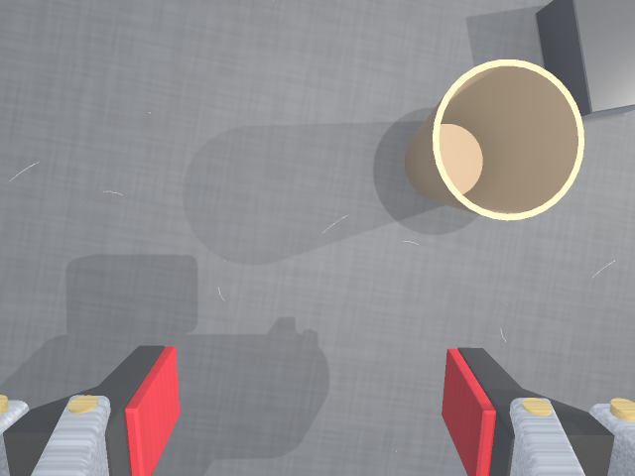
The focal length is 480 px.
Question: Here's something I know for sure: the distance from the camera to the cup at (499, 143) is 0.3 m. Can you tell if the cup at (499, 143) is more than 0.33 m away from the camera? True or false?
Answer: false

